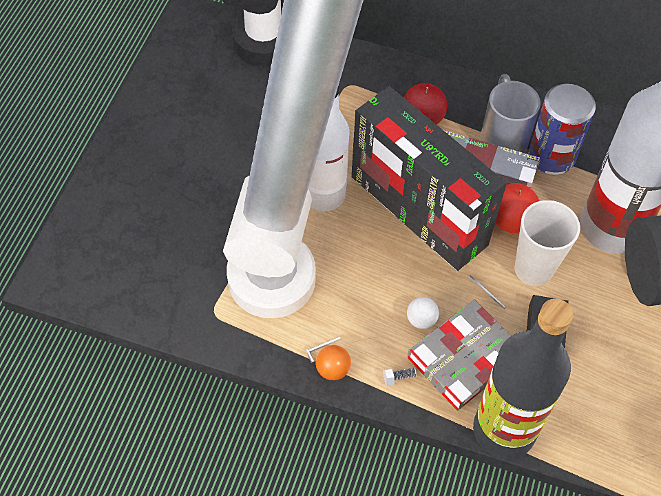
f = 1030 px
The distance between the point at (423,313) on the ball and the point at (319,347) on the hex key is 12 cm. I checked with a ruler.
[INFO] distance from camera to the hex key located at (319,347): 113 cm
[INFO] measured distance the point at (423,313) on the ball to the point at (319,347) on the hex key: 12 cm
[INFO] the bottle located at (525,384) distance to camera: 92 cm
